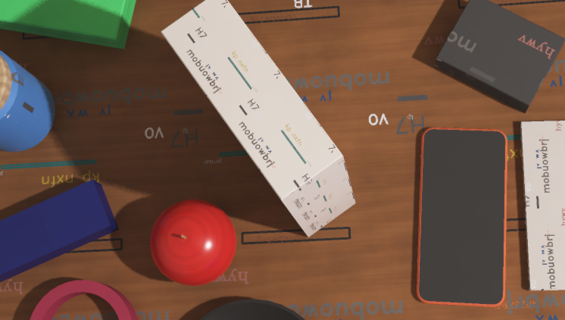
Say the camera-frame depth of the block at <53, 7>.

93.6 cm.

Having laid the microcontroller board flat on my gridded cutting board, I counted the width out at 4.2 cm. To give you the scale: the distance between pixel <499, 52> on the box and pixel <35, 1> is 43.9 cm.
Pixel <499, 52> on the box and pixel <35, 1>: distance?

43.9 cm.

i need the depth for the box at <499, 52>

88.3 cm.

